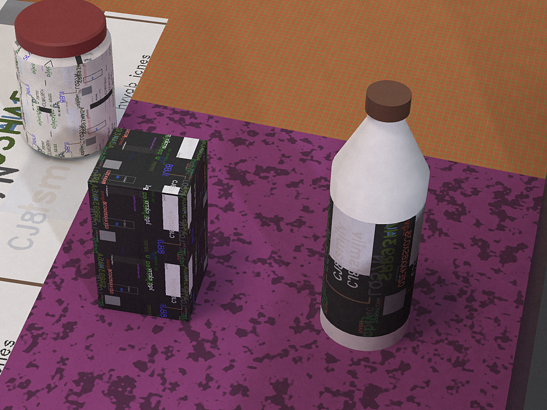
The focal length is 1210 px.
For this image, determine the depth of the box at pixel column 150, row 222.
The depth is 86.5 cm.
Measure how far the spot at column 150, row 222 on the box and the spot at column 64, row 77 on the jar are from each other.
Looks like 20.7 cm.
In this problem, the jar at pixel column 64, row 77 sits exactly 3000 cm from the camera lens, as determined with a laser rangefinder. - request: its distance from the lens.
About 101.1 cm, going by the photo. Is 3000 cm a typo?
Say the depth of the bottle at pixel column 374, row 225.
Roughly 82.6 cm from the viewpoint.
